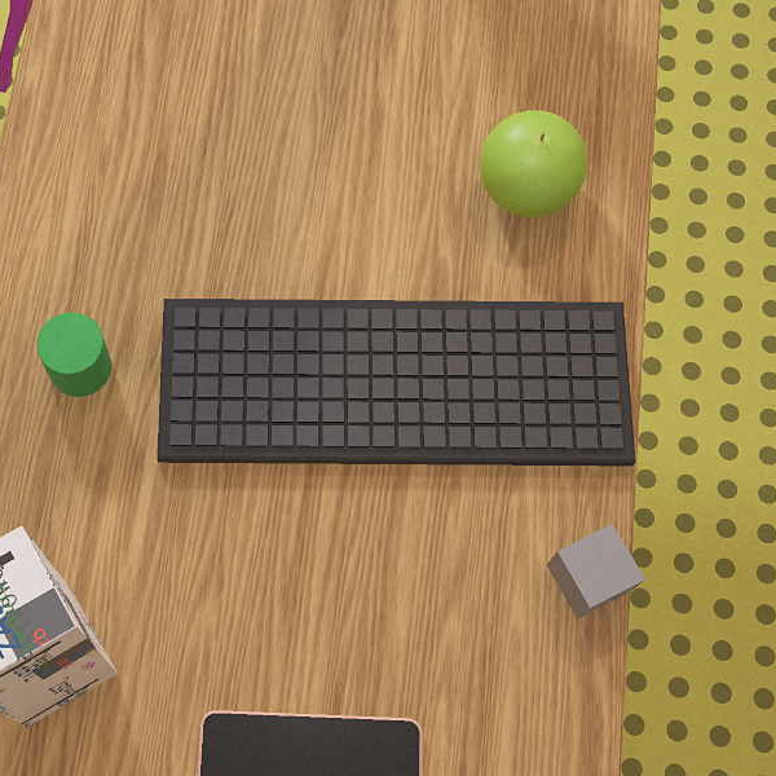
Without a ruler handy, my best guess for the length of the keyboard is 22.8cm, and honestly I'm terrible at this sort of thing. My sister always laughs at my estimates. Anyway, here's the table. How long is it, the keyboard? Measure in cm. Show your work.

Distance ~ 105.4 cm
Edge pixels: (161, 380), (629, 384)
Apparent size = sqrt((629 - 161)**2 + (384 - 380)**2) = 468 px
Focal length ~ 1380 px
Real size = distance * apparent size / focal length = 105.4 * 468 / 1380 = 35.7 cm
